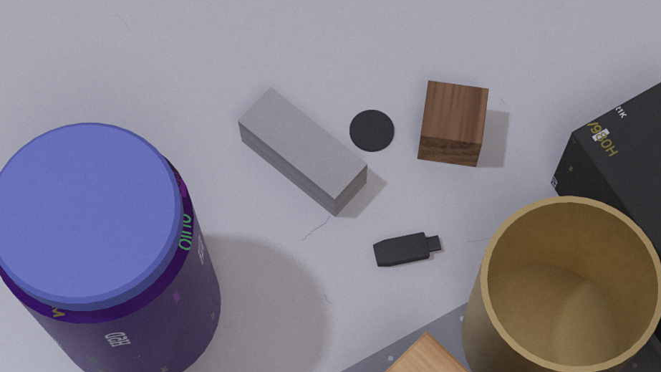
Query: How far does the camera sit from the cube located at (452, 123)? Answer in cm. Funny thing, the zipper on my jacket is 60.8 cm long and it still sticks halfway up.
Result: About 64.5 cm from the camera.
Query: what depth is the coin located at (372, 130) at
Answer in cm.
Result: 67.5 cm, roughly.
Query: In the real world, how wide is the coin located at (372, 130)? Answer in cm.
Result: Something like 2.4 cm.
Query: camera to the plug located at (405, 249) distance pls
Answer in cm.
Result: 64.8 cm from the camera.
